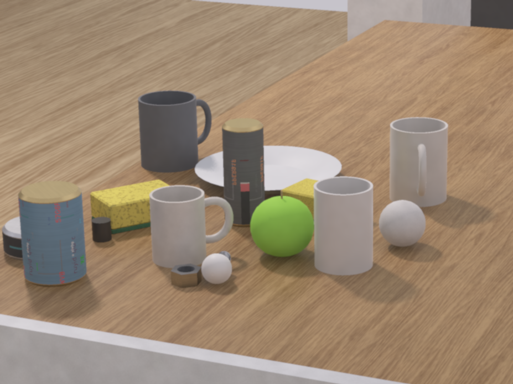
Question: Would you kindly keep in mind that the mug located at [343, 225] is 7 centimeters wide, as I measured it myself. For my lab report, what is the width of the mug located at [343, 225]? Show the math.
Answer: Actual span = 7.0 cm (your figure)
No estimate is needed, so the answer is 7.0 cm.
